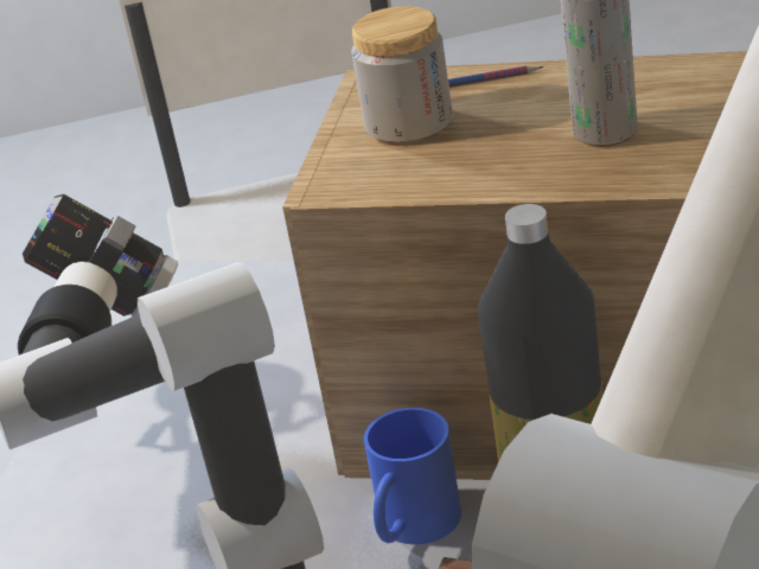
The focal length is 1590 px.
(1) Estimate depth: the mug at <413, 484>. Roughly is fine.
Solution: 131 cm
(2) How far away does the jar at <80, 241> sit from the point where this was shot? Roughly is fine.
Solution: 144 cm
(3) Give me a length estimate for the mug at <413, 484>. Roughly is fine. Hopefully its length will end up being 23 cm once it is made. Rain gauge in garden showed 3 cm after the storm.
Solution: 11 cm
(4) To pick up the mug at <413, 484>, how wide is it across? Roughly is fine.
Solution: 7 cm
